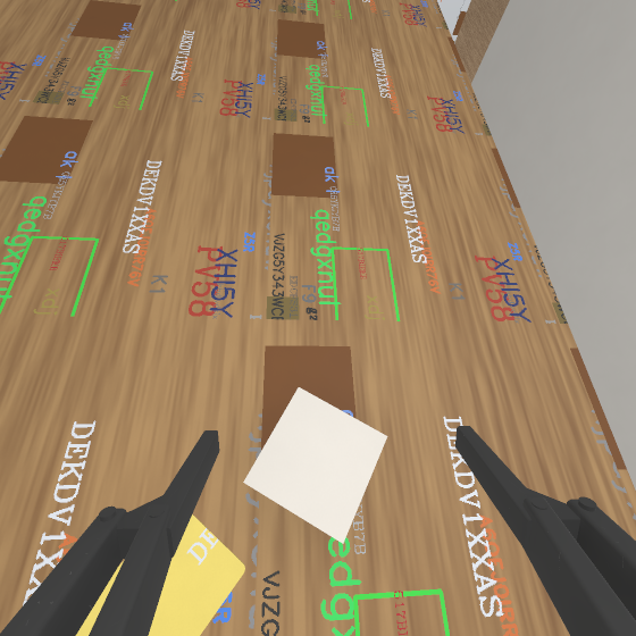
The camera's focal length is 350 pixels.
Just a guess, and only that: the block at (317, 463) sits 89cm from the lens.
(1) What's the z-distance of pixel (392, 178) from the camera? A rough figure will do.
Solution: about 34cm
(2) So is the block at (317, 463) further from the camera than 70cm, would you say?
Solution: no
